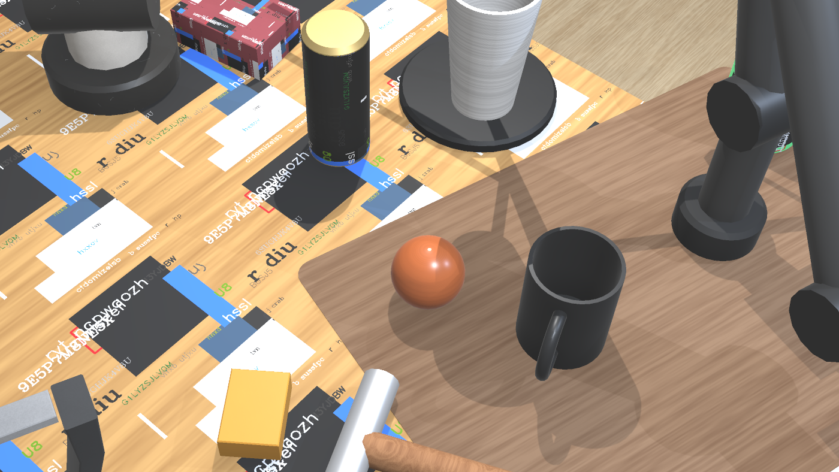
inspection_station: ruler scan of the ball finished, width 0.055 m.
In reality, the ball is 0.055 m wide.
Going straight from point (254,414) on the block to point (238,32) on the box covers 0.381 m.
